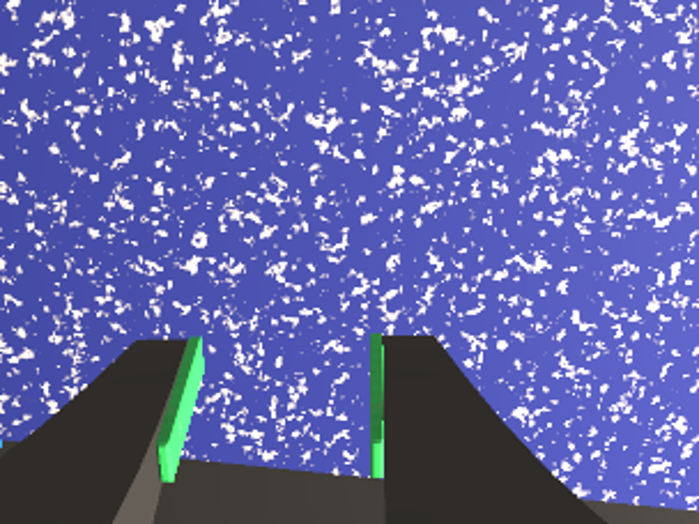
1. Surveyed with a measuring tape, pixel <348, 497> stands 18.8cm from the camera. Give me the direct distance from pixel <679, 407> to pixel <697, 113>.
5.3cm
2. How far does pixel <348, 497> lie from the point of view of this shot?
18.8cm
